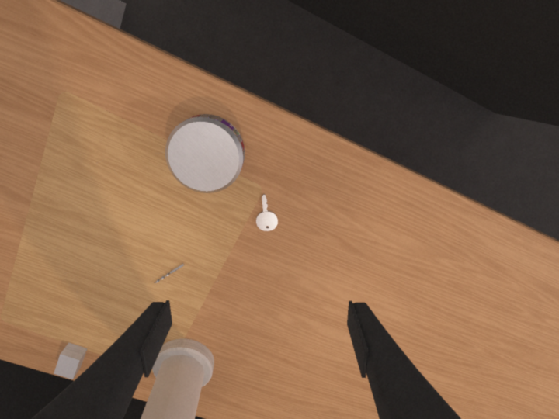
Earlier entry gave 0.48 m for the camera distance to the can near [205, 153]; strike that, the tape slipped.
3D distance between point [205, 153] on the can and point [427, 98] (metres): 1.16
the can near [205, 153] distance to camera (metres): 0.37
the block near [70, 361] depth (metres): 0.49
